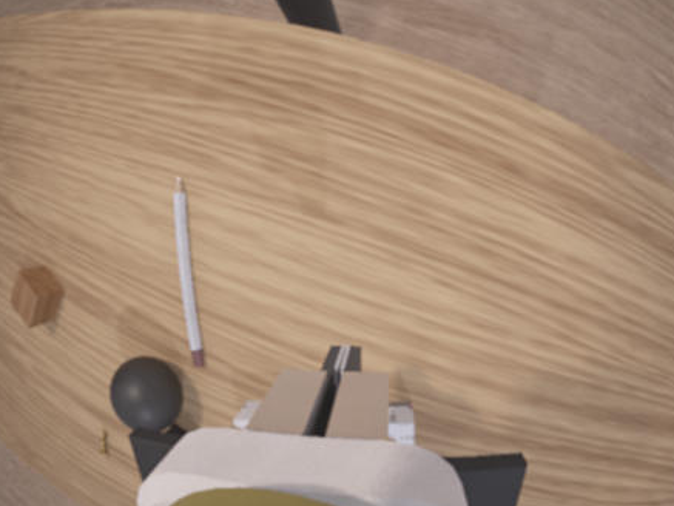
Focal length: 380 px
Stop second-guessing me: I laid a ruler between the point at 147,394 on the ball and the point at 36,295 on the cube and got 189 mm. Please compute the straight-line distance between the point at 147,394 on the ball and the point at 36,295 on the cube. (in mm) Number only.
189
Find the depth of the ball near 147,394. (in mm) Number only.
291
